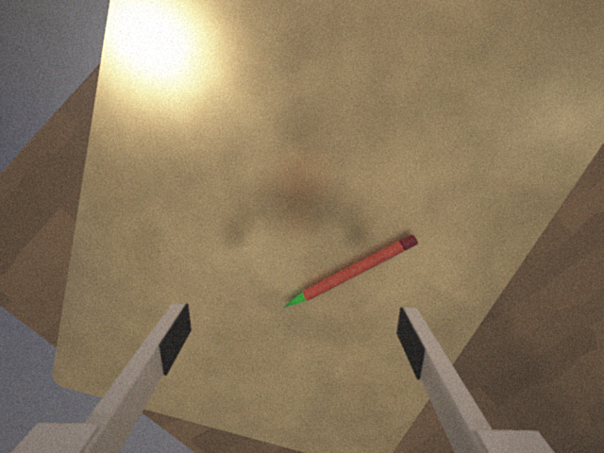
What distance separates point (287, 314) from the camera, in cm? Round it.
21
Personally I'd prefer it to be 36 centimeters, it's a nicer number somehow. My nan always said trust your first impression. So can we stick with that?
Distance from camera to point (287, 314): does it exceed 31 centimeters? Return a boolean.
False
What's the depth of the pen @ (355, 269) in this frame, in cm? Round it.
19
